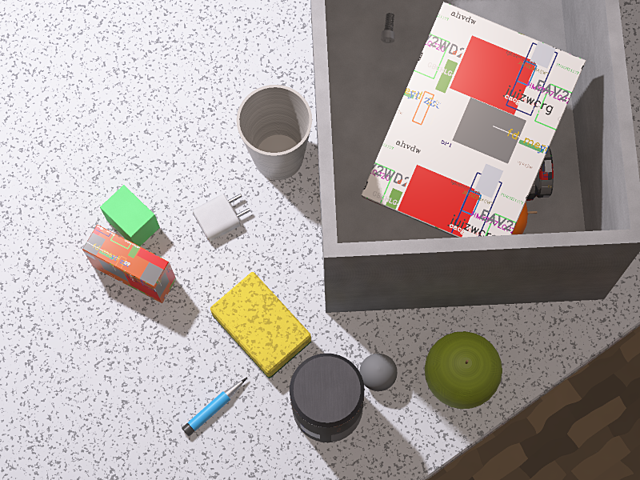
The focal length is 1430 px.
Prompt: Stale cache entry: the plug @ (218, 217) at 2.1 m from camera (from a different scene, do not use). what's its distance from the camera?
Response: 1.55 m

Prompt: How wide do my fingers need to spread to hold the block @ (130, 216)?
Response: 0.04 m

